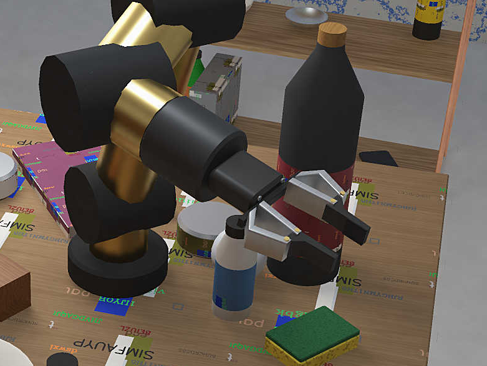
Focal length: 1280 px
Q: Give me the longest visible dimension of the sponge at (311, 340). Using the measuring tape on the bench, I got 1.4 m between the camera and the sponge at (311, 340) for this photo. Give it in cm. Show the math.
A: Distance from the camera = 140.0 cm (your figure)
Endpoints: (275, 357), (347, 322)
Size in the image = sqrt((347 - 275)^2 + (357 - 322)^2) = 80 px
Physical size = distance from the camera * size in the image / focal length = 140.0 * 80 / 1280 = 8.8 cm
